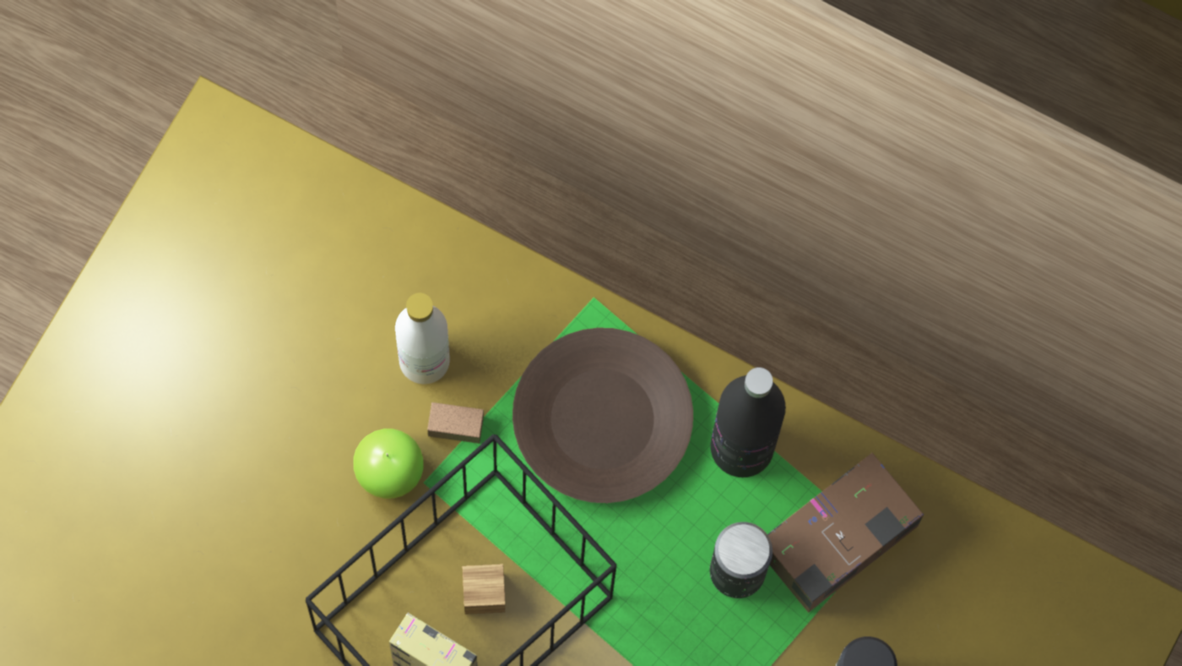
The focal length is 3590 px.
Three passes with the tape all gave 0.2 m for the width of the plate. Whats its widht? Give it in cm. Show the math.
Actual size = 20.0 cm, as given
No estimate is needed, so the answer is 20.0 cm.
